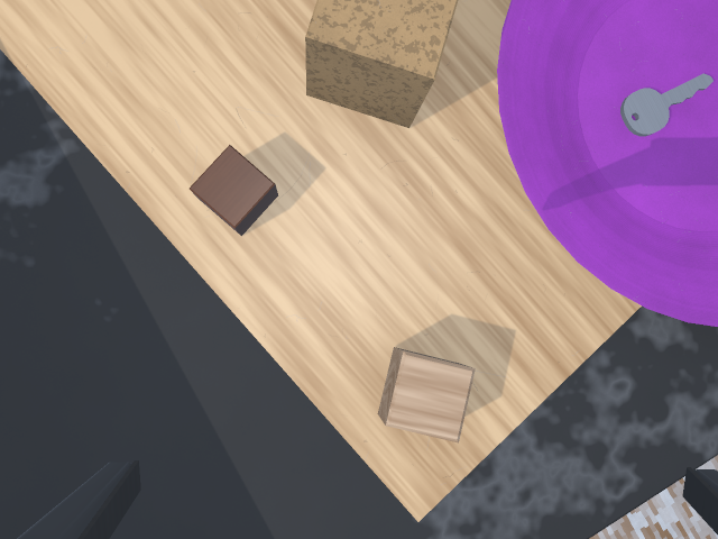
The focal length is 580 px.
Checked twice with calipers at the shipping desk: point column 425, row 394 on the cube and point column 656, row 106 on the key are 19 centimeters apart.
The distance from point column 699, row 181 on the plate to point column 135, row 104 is 28.5 centimeters.
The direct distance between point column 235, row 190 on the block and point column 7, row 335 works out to 12.6 centimeters.
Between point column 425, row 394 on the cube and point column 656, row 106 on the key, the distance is 19 centimeters.
